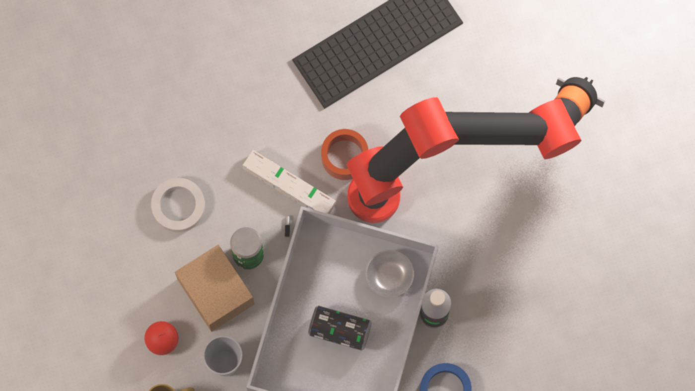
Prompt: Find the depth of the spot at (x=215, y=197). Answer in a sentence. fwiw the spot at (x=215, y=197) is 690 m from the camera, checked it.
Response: I think there's been a mix-up: it looks like 4.89 m, not 690 m.

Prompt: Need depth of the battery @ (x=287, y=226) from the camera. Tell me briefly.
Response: 4.87 m from the camera.

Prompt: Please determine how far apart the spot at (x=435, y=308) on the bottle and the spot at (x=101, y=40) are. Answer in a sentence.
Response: The distance is about 0.96 m.

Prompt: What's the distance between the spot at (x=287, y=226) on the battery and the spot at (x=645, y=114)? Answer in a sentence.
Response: The distance is about 0.81 m.

